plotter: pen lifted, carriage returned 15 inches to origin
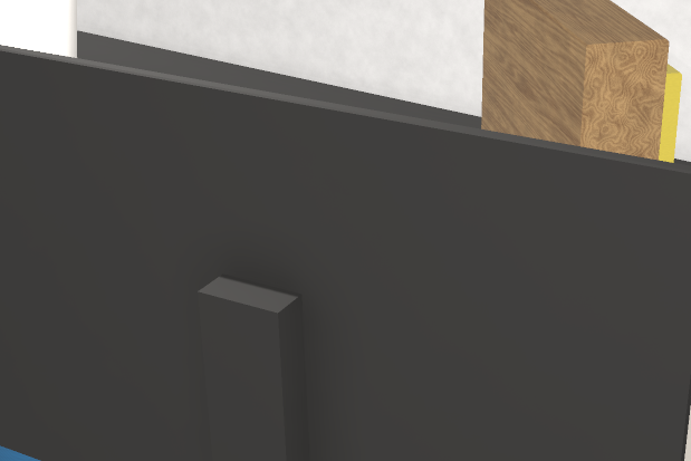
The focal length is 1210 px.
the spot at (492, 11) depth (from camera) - 109.8 inches.
